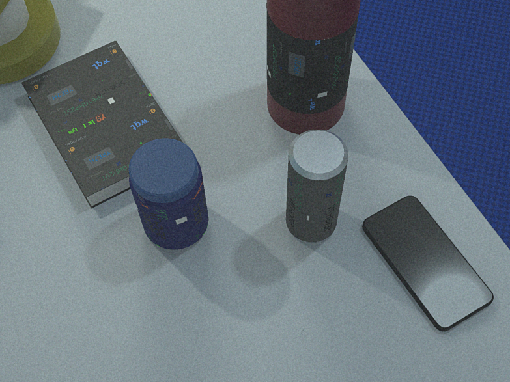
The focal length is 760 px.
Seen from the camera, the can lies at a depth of 66.7cm.
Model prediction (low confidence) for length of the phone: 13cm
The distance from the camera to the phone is 75.7cm.
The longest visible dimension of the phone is 13.9cm.
